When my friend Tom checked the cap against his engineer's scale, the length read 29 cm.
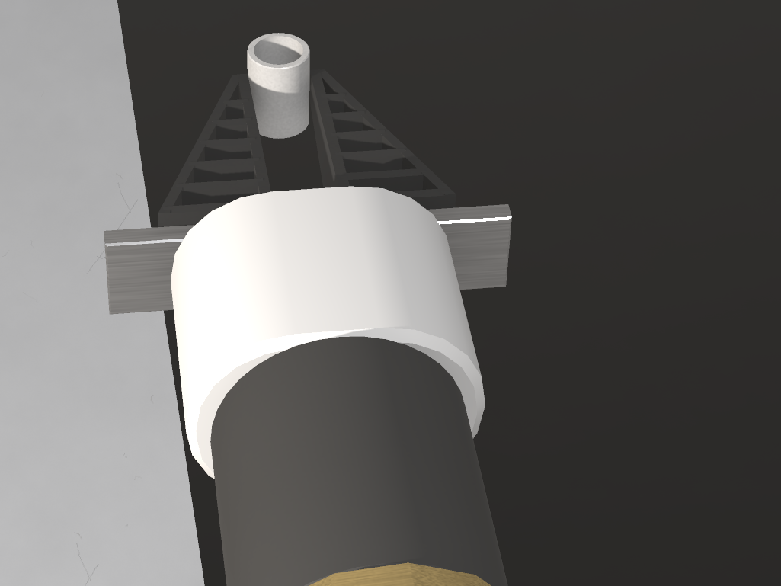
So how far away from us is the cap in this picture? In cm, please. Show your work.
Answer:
29 cm can't be right, so I'll go by the picture.
Real span ≈ 2.9 cm
Opposite edges: (278, 33), (278, 138)
Span in pixels = 138 - 33 = 105 px
Focal length ≈ 2250 px
Depth = focal length * real span / span in pixels = 2250 * 2.9 / 105 = 62.1 cm
